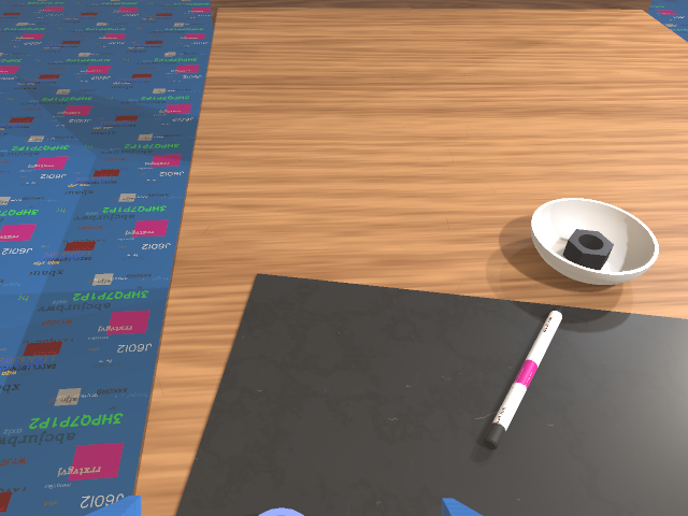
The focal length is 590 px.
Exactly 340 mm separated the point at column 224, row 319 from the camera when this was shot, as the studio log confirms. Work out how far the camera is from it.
340 mm

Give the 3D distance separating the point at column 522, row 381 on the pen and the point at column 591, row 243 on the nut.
approx. 133 mm

